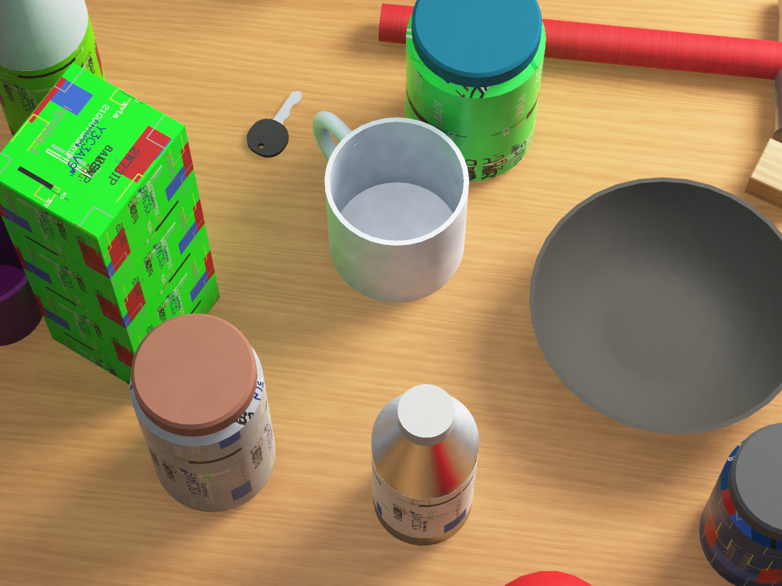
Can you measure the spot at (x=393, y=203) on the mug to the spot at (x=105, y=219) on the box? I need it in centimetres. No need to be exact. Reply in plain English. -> 28 centimeters
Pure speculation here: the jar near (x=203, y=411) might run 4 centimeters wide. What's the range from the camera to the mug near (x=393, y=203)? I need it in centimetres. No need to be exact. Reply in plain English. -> It's about 122 centimeters away.
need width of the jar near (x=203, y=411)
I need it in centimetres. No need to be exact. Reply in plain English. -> My estimate is 7 centimeters.
